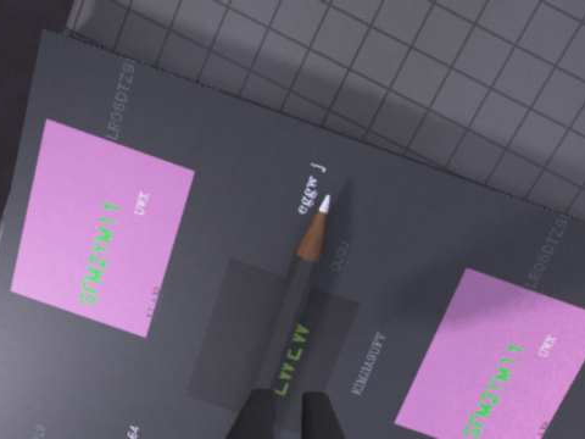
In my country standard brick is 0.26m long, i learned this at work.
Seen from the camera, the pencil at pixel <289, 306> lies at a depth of 0.143m.
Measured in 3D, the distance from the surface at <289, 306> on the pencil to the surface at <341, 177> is 0.039m.
